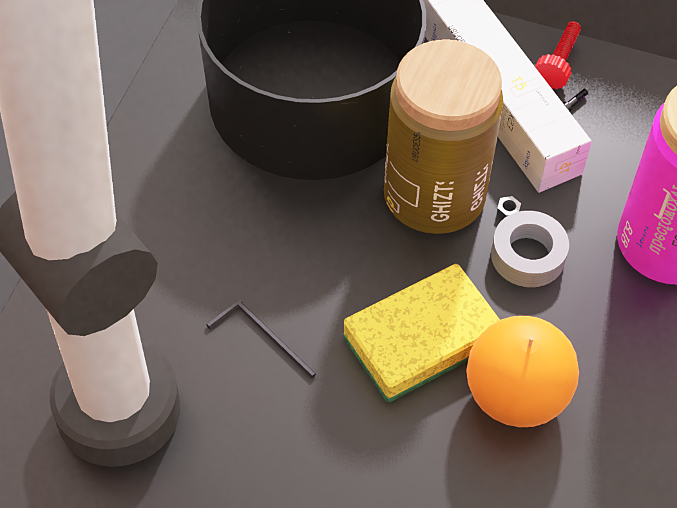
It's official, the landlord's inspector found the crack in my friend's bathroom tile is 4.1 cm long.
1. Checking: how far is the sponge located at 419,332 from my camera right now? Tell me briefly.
The sponge located at 419,332 sits 90.8 cm from the camera.
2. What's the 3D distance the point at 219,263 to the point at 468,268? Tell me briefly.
Going straight from the point at 219,263 to the point at 468,268 covers 18.3 cm.
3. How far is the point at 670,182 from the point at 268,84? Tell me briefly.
Straight-line distance, the point at 670,182 to the point at 268,84: 34.6 cm.
